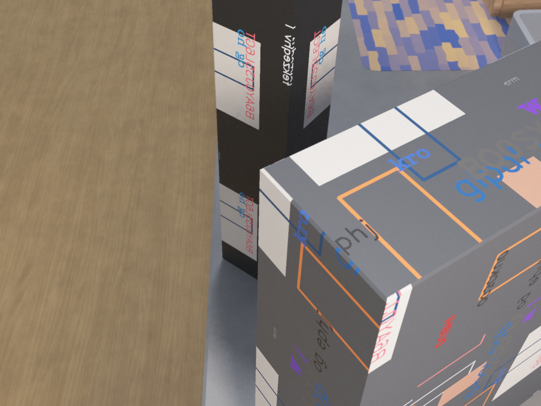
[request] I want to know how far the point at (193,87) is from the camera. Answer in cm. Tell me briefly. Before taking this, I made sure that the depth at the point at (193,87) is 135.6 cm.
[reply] That's given as 135.6 cm.
